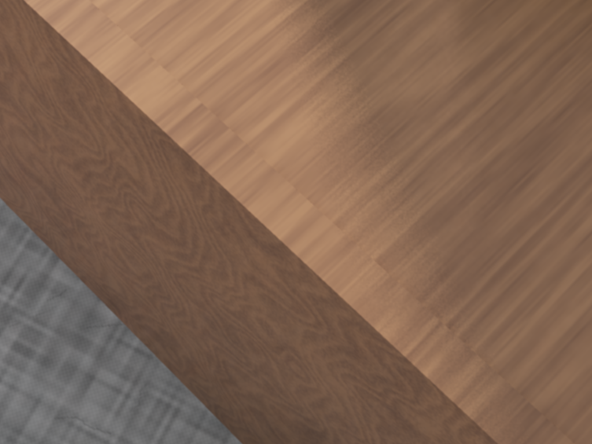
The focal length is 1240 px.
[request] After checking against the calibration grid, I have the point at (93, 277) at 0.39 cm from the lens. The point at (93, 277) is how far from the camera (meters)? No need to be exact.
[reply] 0.39 cm can't be right. It looks like about 0.39 m.
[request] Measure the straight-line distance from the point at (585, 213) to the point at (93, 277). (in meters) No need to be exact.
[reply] about 0.19 m
